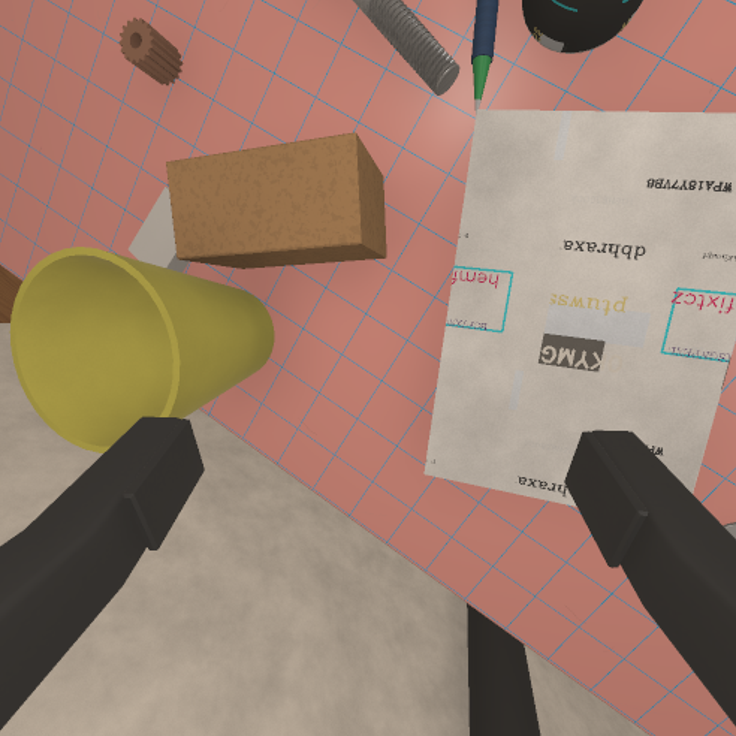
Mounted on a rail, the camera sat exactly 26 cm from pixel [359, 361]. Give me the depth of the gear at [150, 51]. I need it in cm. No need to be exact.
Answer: 23
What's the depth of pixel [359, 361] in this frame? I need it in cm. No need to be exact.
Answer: 26
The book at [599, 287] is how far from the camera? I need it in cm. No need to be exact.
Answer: 19
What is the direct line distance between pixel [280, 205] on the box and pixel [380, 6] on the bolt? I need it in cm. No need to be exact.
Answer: 13
